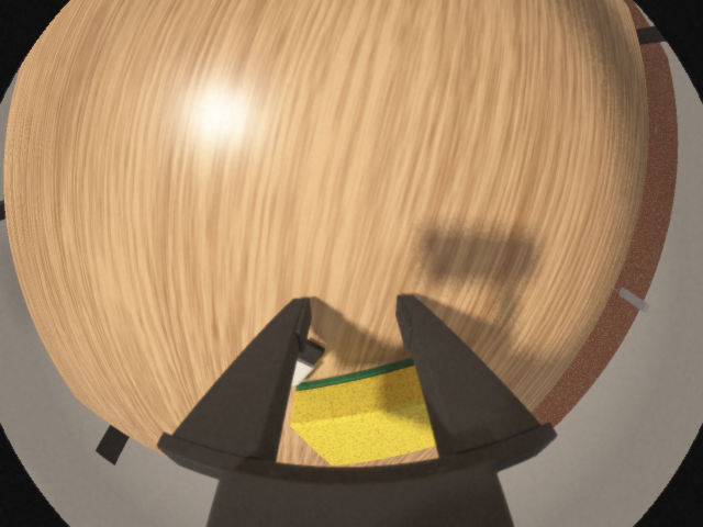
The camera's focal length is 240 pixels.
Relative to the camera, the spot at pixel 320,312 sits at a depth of 12 centimeters.
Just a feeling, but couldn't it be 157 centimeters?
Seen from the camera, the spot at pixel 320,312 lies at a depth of 12 centimeters.
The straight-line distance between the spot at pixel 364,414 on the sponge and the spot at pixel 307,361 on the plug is 4 centimeters.
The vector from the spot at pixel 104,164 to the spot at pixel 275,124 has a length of 12 centimeters.
